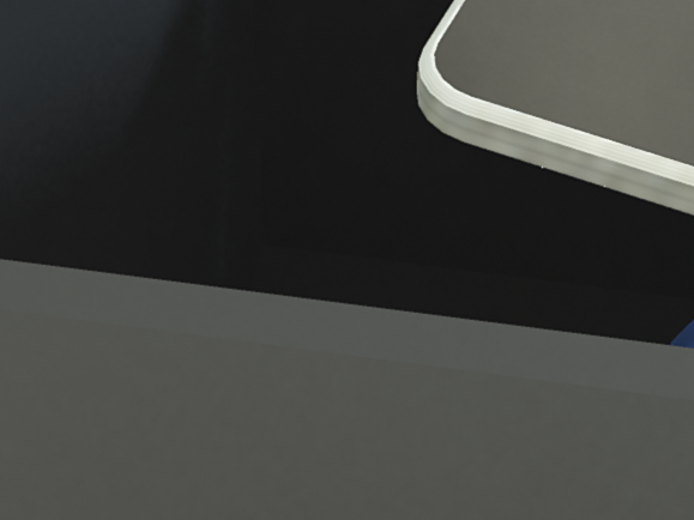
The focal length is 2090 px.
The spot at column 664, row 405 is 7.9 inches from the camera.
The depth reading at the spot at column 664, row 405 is 7.9 inches.
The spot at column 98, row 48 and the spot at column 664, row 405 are 6.8 inches apart.
